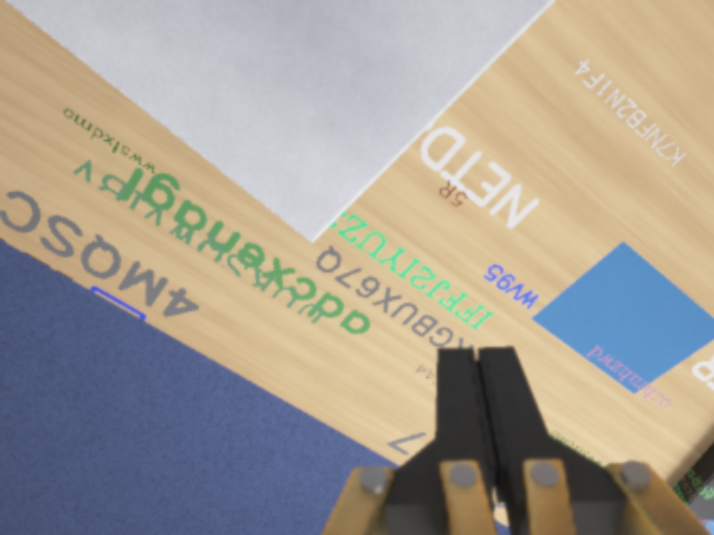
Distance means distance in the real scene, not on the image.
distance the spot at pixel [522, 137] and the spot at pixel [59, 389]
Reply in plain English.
Just about 165.1 cm.

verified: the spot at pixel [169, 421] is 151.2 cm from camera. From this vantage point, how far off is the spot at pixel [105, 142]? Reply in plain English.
Depth: 24.3 cm.

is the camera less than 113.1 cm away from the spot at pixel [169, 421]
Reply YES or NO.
NO

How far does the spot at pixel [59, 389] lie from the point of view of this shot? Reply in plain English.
It's 148.7 cm away.

